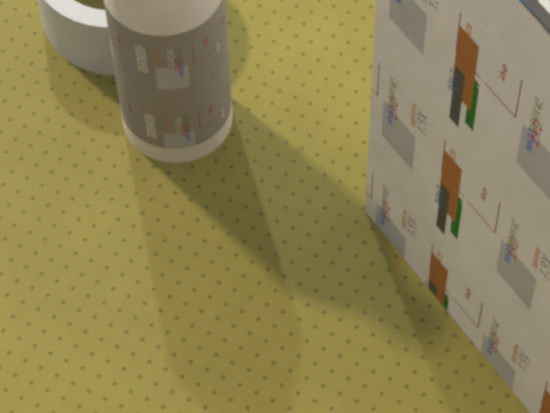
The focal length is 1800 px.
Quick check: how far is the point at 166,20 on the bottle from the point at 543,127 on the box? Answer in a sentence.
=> The point at 166,20 on the bottle and the point at 543,127 on the box are 247 mm apart.
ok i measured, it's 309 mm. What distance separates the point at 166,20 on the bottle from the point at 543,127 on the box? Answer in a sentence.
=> The segment joining the point at 166,20 on the bottle and the point at 543,127 on the box has a length of 309 mm.
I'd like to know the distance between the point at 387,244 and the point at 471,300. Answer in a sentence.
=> The 3D distance between the point at 387,244 and the point at 471,300 comes to 104 mm.
